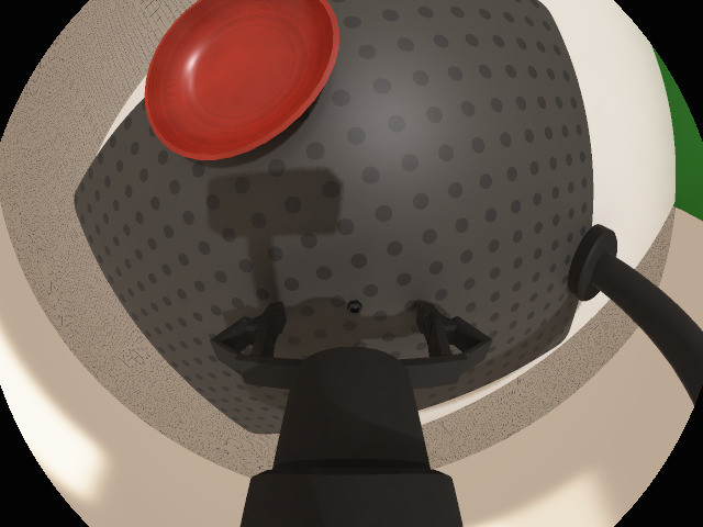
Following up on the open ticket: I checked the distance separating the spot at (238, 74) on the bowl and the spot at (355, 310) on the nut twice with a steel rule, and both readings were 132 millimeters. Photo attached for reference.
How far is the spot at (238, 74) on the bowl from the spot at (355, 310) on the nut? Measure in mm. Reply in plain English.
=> No need to estimate: it's 132 millimeters.
